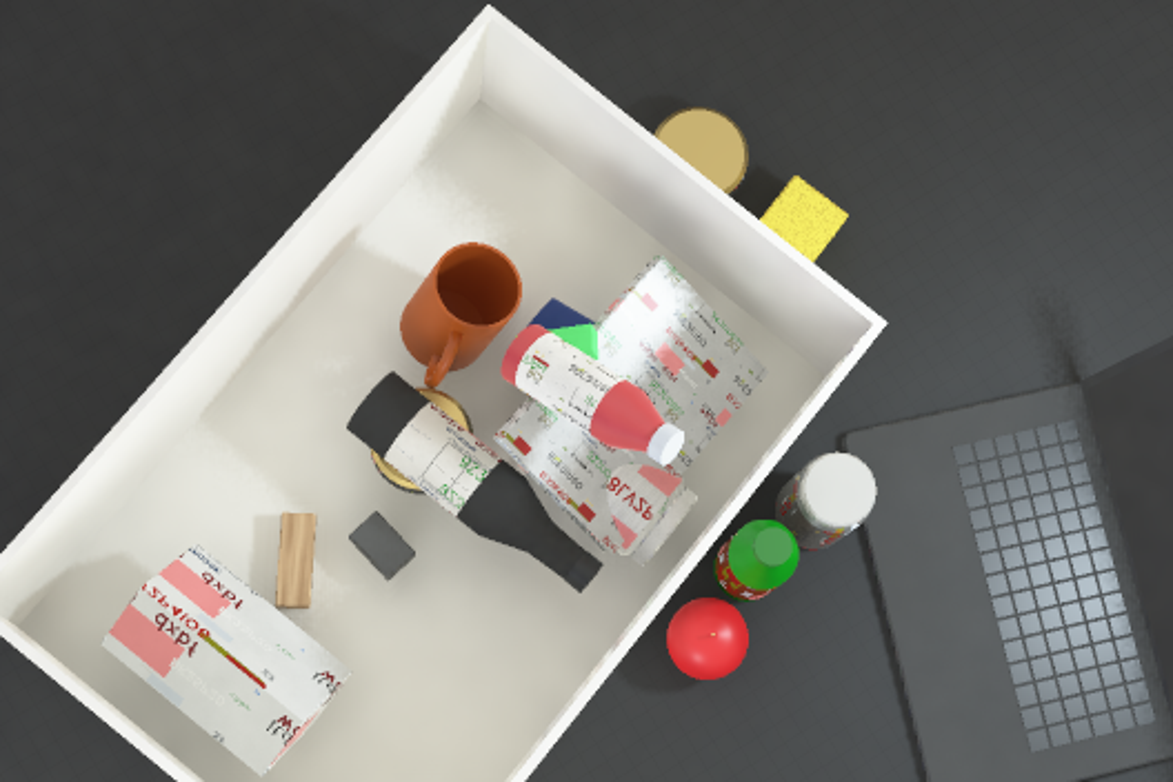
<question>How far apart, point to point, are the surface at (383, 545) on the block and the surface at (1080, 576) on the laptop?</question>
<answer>About 0.59 metres.</answer>
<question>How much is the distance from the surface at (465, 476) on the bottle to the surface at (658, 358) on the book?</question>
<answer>About 0.19 metres.</answer>
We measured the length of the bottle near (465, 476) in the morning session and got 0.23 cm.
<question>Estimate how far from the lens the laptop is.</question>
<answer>About 2.13 metres.</answer>
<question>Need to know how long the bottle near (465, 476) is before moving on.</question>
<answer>It looks closer to 0.23 metres, so I'd double-check that 0.23 cm.</answer>
